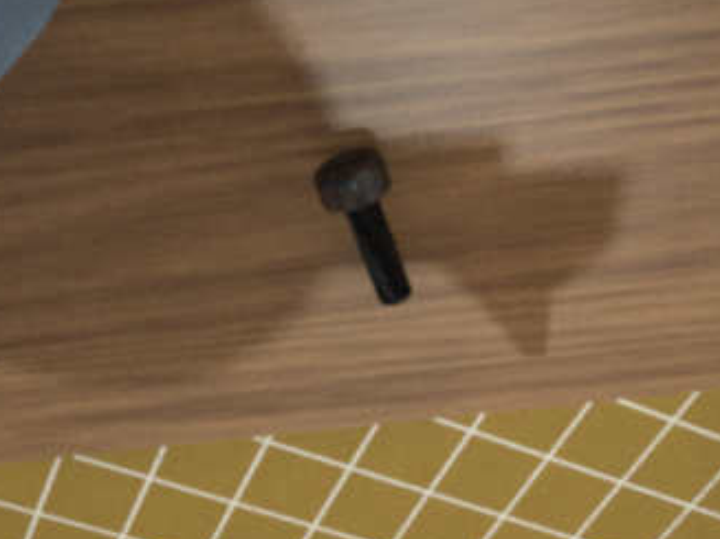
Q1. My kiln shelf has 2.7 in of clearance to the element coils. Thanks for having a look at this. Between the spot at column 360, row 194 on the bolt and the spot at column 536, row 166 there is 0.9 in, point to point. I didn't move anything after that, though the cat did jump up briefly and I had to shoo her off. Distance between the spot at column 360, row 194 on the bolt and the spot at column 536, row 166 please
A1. 0.9 in.

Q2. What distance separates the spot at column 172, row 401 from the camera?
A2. 4.7 in.

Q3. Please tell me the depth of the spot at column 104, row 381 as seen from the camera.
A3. 4.6 in.

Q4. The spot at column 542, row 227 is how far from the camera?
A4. 4.4 in.

